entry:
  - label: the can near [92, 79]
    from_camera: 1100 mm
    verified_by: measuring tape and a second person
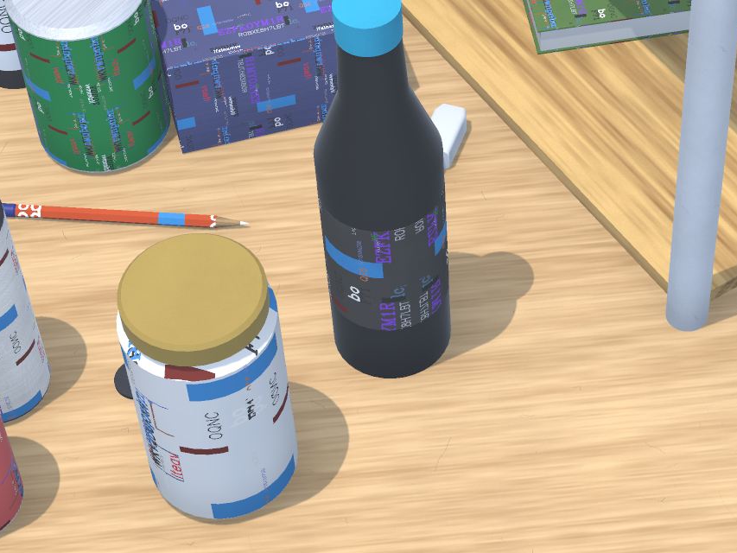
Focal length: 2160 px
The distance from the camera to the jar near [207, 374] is 925 mm.
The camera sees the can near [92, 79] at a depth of 1100 mm.
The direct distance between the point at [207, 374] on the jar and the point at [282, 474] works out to 104 mm.
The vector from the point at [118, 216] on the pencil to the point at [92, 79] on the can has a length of 76 mm.
